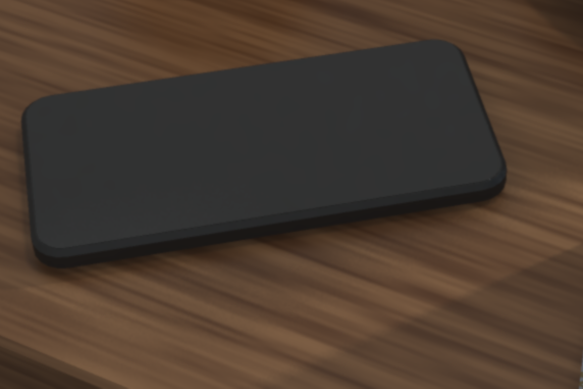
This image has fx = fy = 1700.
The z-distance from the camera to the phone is 0.526 metres.
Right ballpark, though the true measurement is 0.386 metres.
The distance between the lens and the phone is 0.386 metres.
